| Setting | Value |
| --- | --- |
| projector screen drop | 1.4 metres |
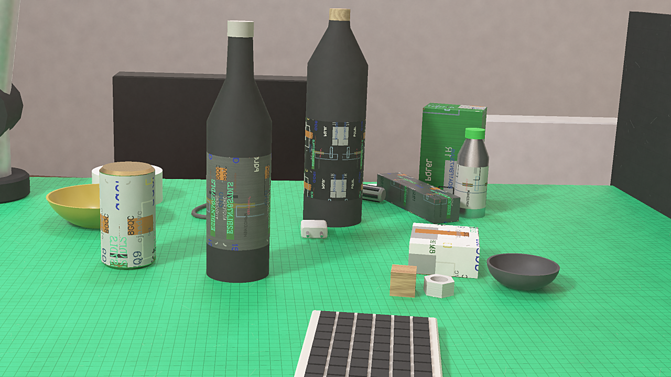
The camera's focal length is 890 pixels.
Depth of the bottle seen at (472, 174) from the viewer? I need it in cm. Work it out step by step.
True span: about 4.8 cm
Opposite edges: (456, 171), (487, 174)
Span in pixels = sqrt((487 - 456)^2 + (174 - 171)^2) = 31 px
Distance = focal length * true span / span in pixels = 890 * 4.8 / 31 = 137.8 cm
